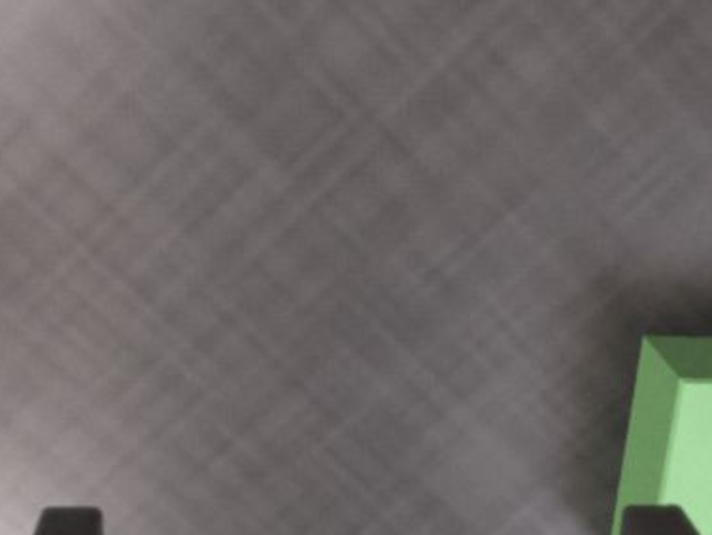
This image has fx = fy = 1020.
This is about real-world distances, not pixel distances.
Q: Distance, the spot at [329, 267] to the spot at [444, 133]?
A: Approx. 3.7 cm
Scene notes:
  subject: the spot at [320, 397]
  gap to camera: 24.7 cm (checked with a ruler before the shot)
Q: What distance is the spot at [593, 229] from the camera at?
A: Approx. 23.8 cm
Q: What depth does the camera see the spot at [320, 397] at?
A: 24.7 cm
